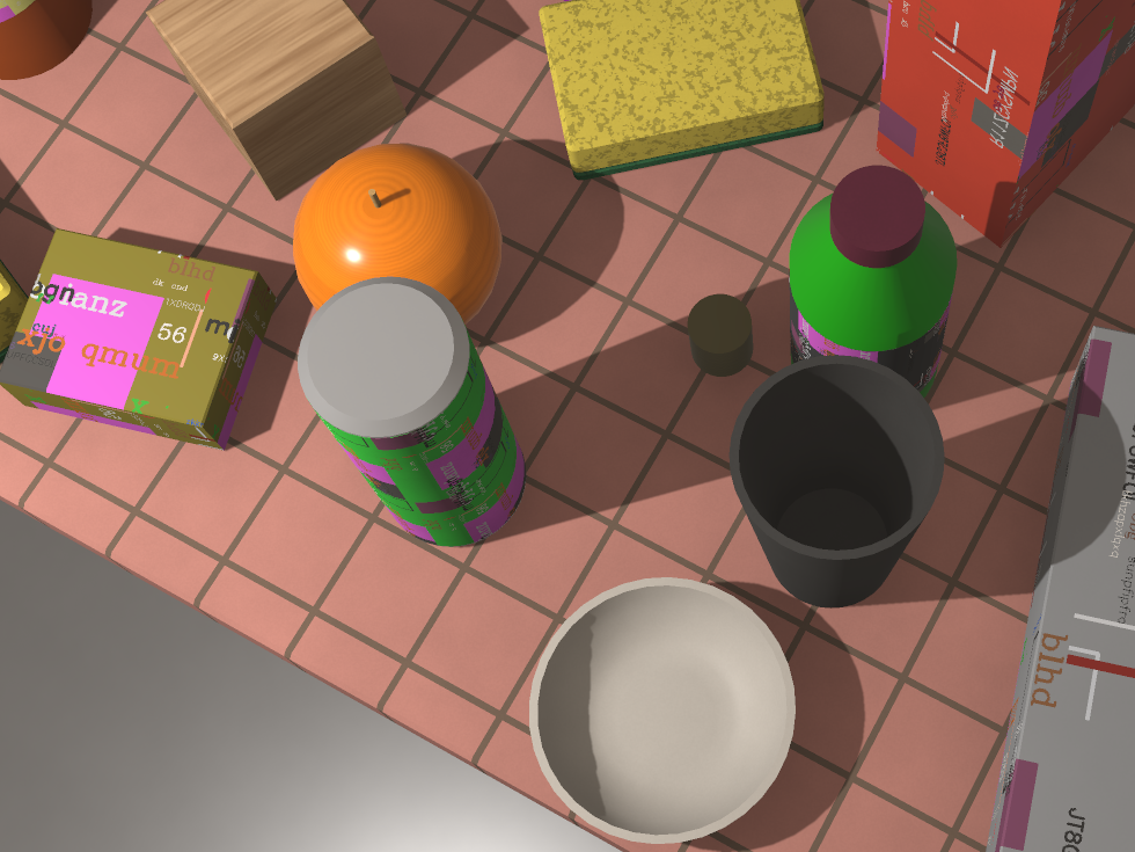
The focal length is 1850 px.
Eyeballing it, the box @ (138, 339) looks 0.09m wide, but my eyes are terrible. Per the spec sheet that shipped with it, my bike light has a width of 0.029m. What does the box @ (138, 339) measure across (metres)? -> 0.086
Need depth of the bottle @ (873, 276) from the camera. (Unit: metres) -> 0.594
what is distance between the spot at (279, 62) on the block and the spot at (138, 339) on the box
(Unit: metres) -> 0.115
